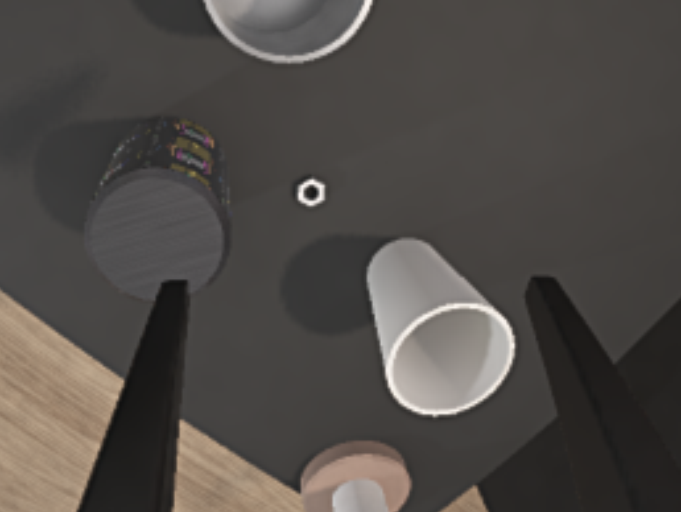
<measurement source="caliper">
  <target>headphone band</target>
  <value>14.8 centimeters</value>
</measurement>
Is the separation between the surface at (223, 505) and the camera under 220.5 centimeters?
yes
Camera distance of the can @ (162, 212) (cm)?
32.2 centimeters
